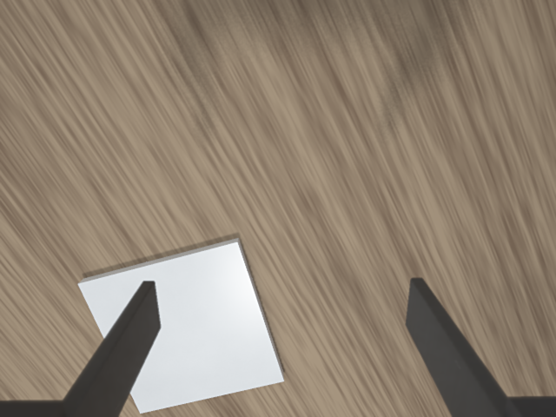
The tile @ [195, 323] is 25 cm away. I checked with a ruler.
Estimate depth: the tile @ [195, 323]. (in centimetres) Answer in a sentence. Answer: The scene depth at the tile @ [195, 323] is 25 centimeters.
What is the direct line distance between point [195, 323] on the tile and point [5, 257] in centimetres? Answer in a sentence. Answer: The 3D distance between point [195, 323] on the tile and point [5, 257] comes to 13 centimeters.
